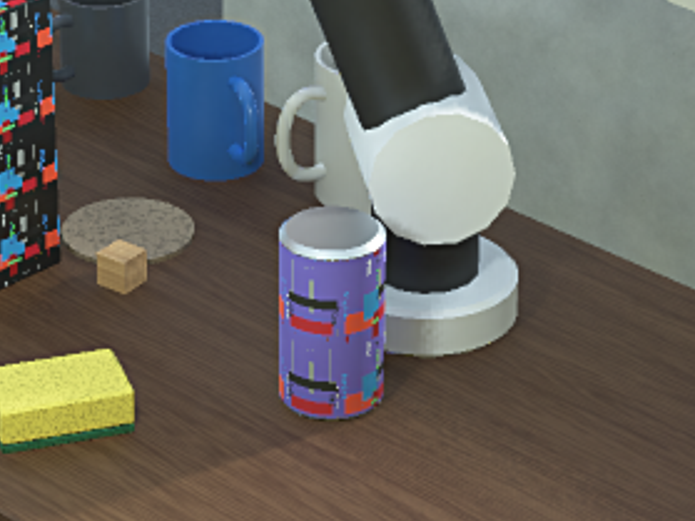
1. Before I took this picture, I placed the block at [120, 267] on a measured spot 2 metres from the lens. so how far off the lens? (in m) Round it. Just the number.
2
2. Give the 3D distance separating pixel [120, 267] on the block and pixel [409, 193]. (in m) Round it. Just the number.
0.2
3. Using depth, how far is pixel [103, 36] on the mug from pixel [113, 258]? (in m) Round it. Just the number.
0.3
